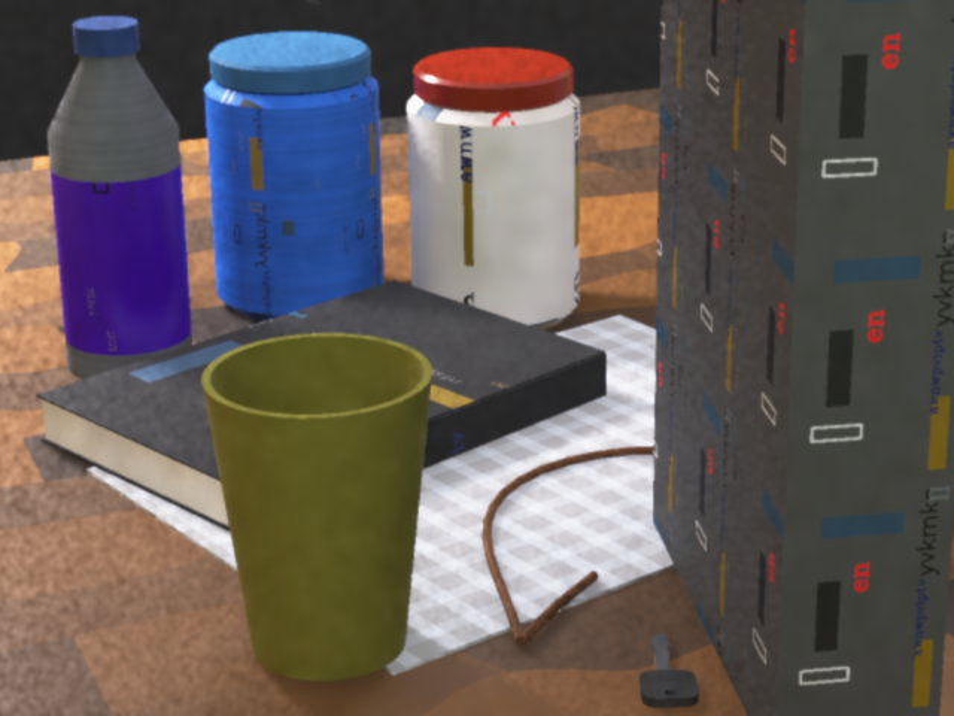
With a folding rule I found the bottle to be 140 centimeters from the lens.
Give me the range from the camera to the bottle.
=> 140 centimeters
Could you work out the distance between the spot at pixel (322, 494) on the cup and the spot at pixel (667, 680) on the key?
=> 19.3 centimeters
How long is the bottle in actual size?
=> 22.5 centimeters
